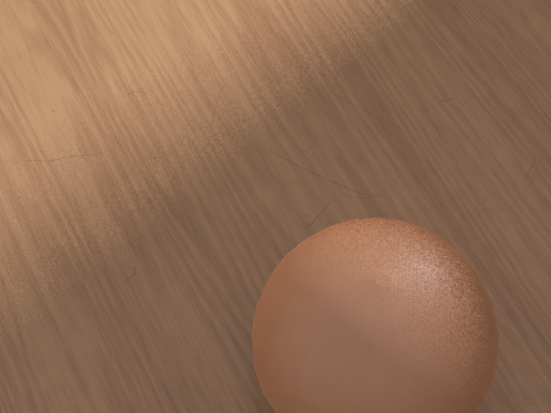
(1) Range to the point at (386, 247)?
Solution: 0.233 m
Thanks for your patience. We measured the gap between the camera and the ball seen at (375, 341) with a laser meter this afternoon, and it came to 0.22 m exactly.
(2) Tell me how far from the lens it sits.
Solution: 0.22 m
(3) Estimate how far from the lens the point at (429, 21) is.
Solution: 0.339 m
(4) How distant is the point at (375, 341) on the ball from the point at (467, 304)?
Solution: 0.023 m
